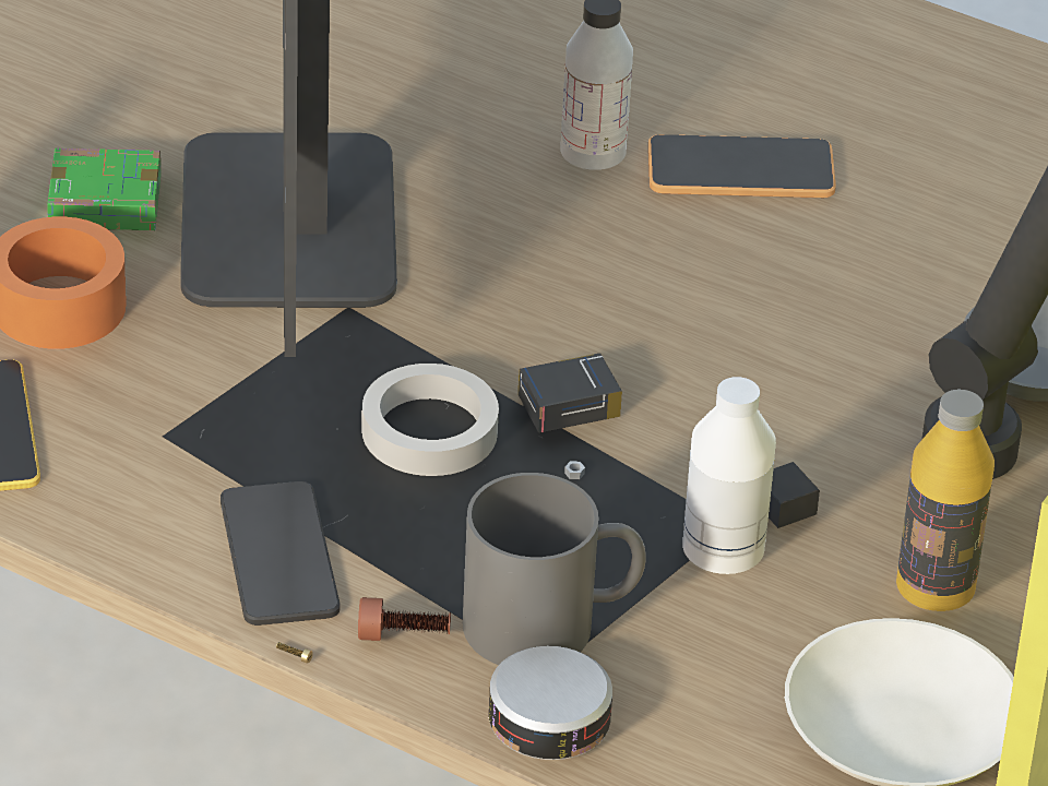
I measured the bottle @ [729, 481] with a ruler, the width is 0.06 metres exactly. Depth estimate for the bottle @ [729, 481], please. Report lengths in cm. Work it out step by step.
Actual span ≈ 6.0 cm (given)
Edges: (689, 471), (771, 479)
Span in pixels = √((771 − 689)² + (479 − 471)²) = 82 px
Focal length ≈ 4100 px
Distance = focal length × actual span / span in pixels = 4100 × 6.0 / 82 = 300.0 cm
